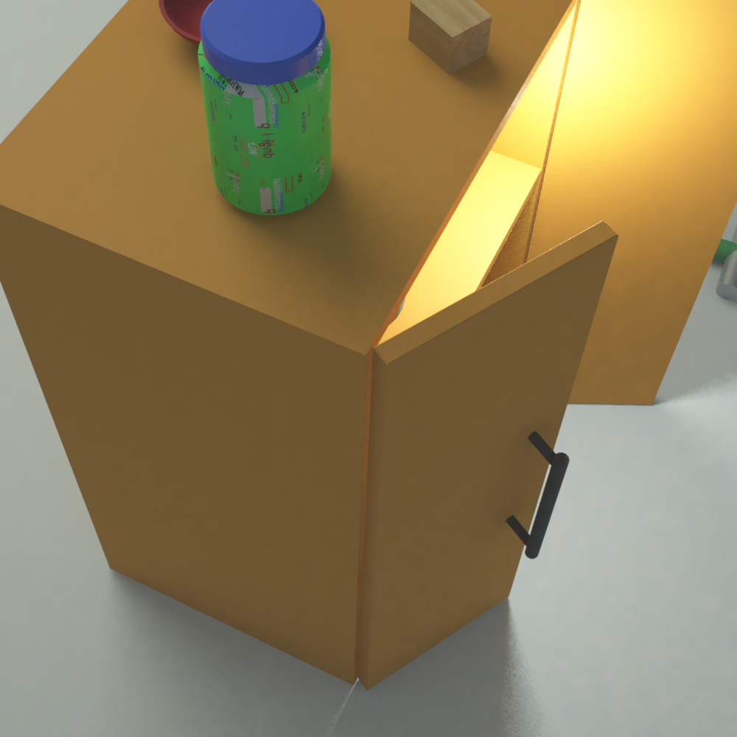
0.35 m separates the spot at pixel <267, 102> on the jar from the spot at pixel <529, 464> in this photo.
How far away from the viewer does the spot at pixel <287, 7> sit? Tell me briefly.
Depth: 0.56 m.
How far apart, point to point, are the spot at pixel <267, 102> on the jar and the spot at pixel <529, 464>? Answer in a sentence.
No need to estimate: it's 0.35 m.
